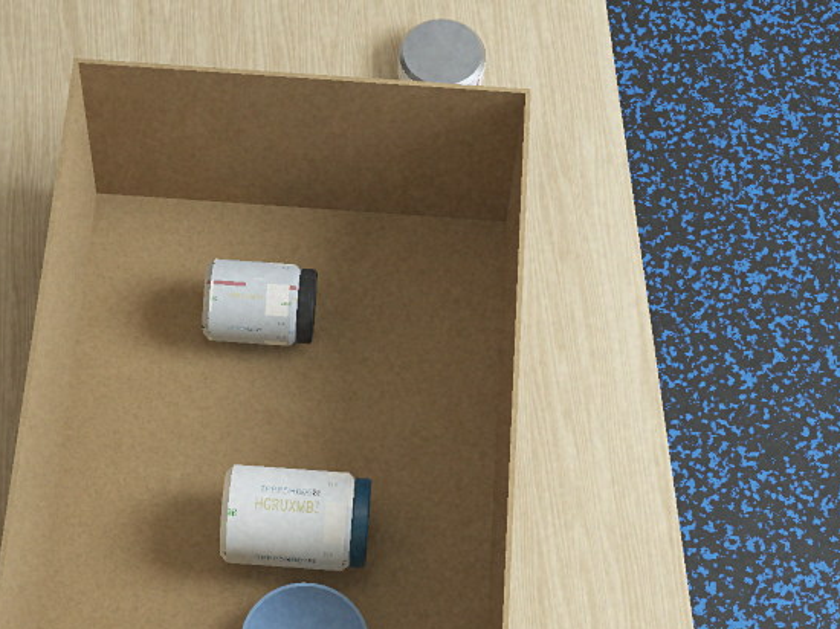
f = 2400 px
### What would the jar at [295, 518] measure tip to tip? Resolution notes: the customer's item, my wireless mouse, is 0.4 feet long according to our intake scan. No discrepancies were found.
around 0.4 feet

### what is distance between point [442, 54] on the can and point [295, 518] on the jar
around 1.8 feet

